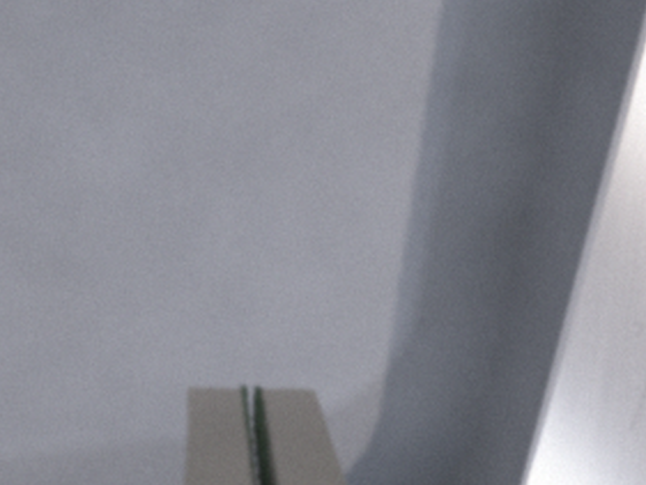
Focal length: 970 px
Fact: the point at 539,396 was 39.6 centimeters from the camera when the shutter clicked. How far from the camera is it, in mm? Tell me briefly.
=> Measured from the camera, the point at 539,396 is 396 mm away.
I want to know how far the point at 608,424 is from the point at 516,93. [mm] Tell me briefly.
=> The Euclidean distance from the point at 608,424 to the point at 516,93 measures 196 mm.
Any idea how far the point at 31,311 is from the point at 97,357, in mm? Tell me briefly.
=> The Euclidean distance from the point at 31,311 to the point at 97,357 measures 35 mm.
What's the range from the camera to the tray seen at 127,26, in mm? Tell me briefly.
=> Seen from the camera, the tray seen at 127,26 lies at a depth of 297 mm.
